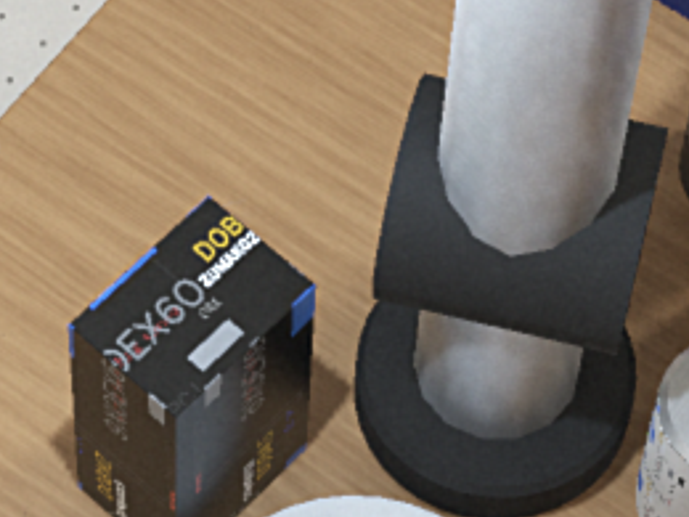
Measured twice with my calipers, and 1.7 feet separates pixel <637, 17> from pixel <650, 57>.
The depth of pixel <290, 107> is 7.3 feet.
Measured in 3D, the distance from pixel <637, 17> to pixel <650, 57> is 1.7 feet.
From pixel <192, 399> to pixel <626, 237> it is 0.8 feet.
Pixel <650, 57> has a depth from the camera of 7.4 feet.
